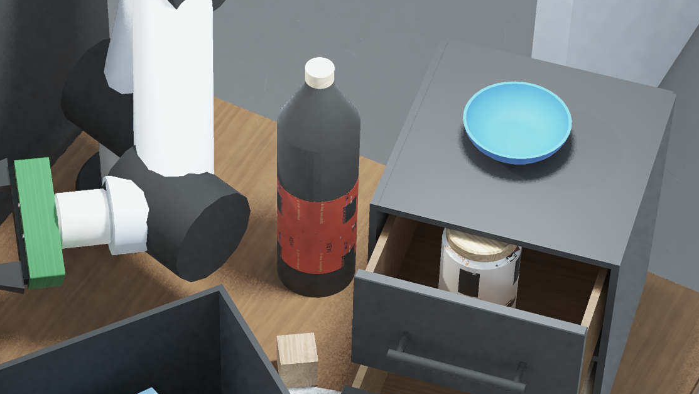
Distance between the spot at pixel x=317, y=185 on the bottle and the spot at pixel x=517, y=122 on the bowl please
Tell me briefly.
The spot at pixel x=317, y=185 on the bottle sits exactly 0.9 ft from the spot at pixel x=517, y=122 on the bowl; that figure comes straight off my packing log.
I get 0.9 ft.
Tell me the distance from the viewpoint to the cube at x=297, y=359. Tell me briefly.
That's 10.3 ft.
